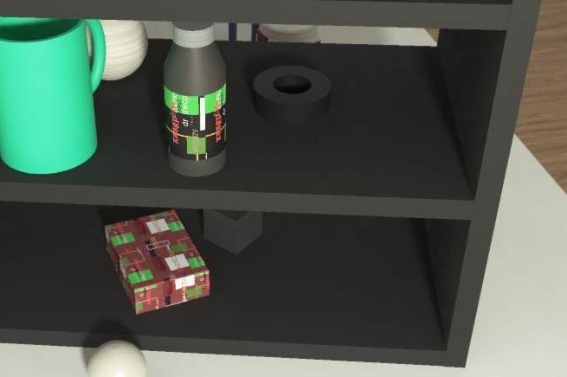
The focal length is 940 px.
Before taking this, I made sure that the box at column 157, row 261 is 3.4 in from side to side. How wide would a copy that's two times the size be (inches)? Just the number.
6.8

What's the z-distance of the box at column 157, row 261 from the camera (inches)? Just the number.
38.2

